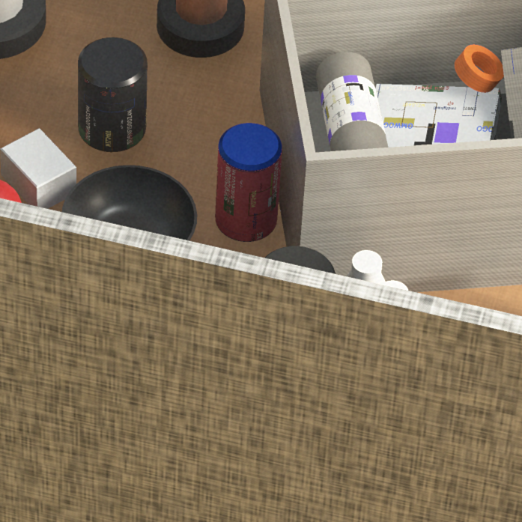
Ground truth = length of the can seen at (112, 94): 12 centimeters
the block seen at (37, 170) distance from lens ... 329 centimeters
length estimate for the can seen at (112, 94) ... 12 centimeters
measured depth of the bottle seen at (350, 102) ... 329 centimeters
